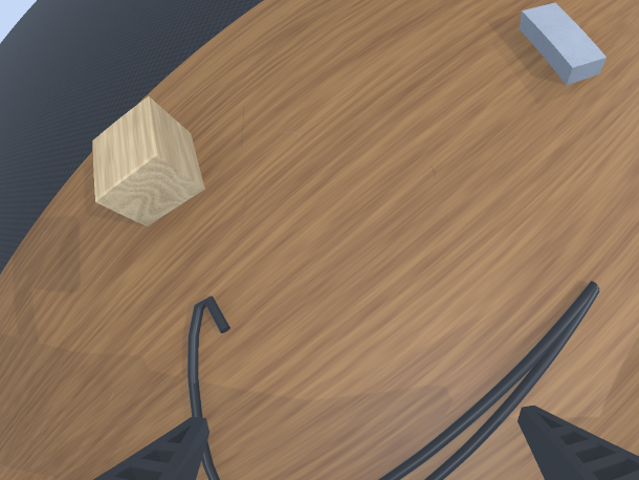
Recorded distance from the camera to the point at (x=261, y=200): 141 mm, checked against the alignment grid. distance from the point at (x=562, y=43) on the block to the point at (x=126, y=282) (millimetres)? I get 205 mm.
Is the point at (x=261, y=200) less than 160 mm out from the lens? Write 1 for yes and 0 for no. 1
